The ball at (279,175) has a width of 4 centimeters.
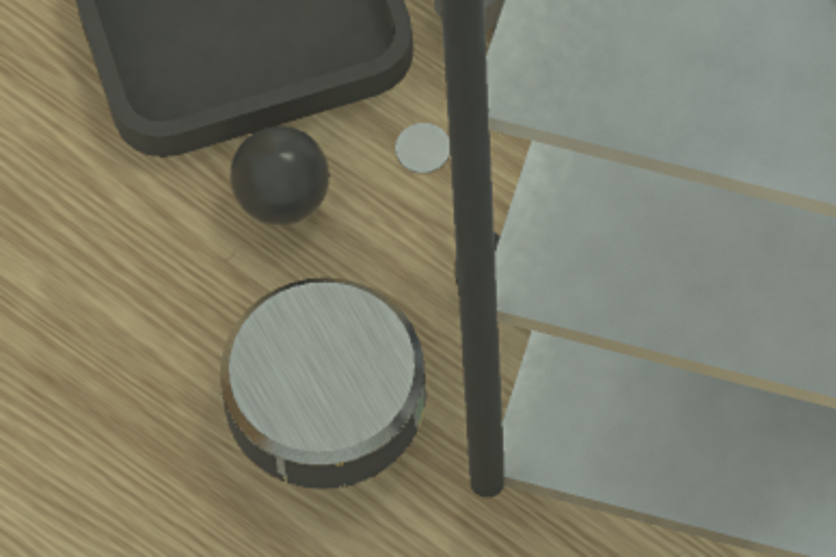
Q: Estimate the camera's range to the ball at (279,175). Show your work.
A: True size = 4.0 cm (from the question)
Edge pixels: (245, 210), (313, 141)
Size in the image = √((313 - 245)² + (210 - 141)²) = 97 px
Focal length ≈ 5000 px
Depth = focal length × true size / size in the image = 5000 × 4.0 / 97 = 206.2 cm
